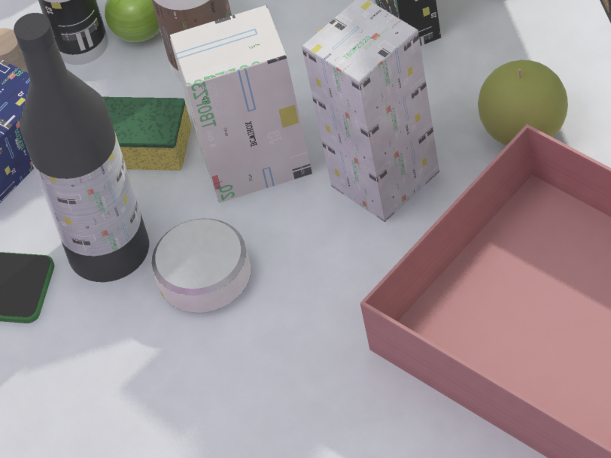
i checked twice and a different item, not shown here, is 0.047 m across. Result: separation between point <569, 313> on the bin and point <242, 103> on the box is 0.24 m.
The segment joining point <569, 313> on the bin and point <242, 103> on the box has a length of 0.24 m.
